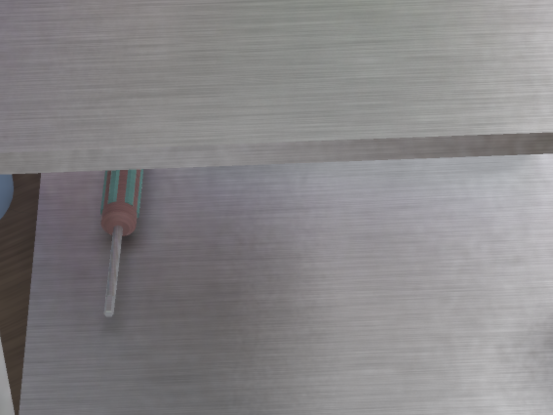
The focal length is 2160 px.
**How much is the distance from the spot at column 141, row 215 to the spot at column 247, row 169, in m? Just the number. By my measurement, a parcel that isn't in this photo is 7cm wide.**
0.06

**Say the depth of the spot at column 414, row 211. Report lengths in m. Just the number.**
1.059

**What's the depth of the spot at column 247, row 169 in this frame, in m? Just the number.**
1.084

